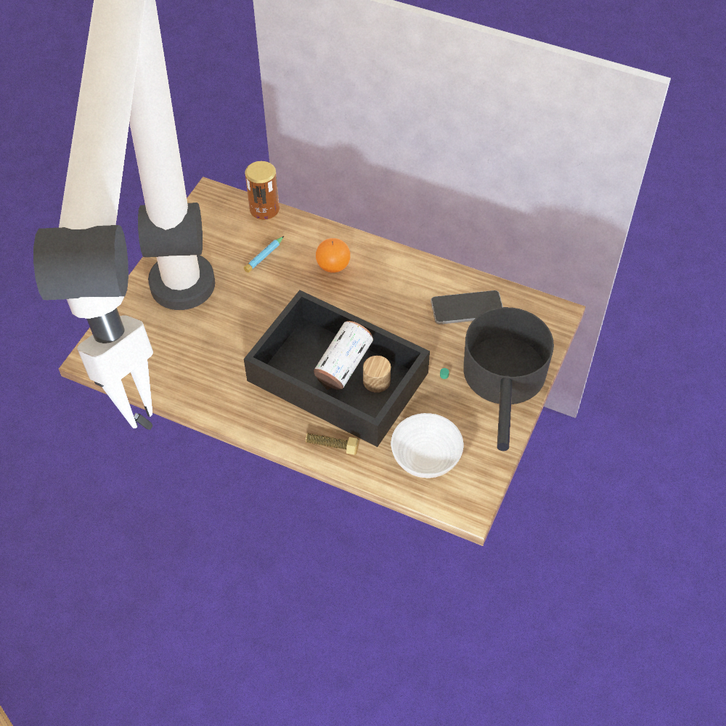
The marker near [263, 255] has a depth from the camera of 239 cm.
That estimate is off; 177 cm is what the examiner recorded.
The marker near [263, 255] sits 177 cm from the camera.
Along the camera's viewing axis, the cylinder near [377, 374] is 160 cm out.
